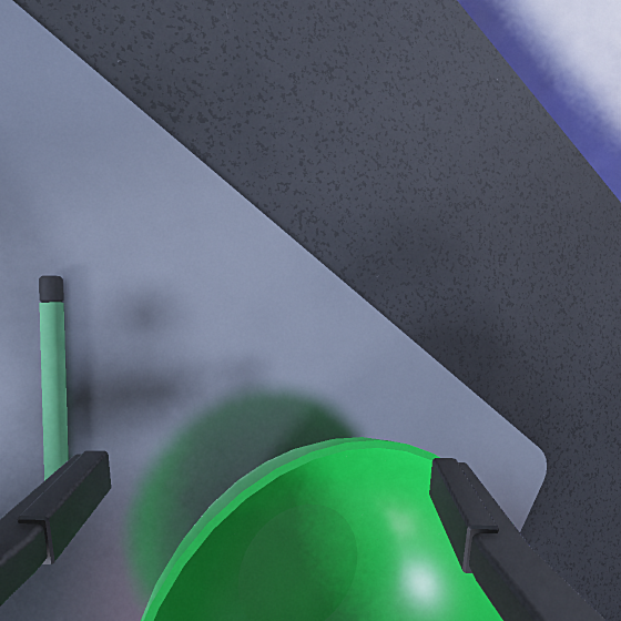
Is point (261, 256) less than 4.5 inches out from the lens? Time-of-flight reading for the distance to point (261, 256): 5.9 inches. No.
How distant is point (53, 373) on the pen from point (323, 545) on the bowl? About 4.5 inches.
